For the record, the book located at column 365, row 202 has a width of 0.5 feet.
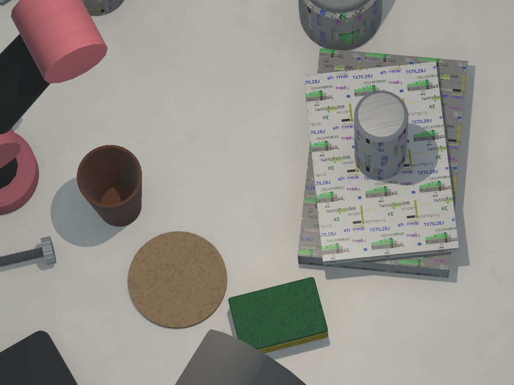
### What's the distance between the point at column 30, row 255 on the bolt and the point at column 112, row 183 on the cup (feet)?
0.4

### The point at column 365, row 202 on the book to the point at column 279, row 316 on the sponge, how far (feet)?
0.5

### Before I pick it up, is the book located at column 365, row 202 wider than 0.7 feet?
no

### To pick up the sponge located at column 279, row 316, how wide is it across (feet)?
0.2

